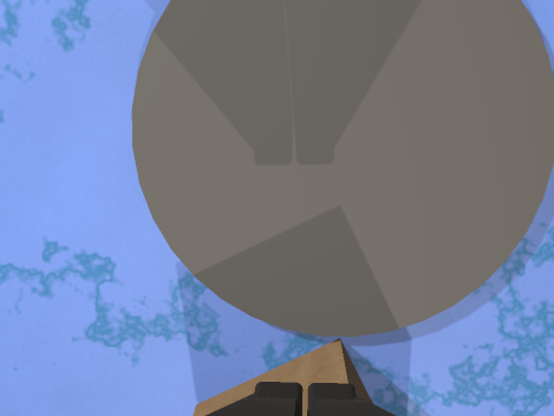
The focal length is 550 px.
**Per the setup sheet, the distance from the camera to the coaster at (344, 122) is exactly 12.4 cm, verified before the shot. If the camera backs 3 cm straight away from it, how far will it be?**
15.4 cm

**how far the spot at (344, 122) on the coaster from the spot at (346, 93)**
~0.6 cm

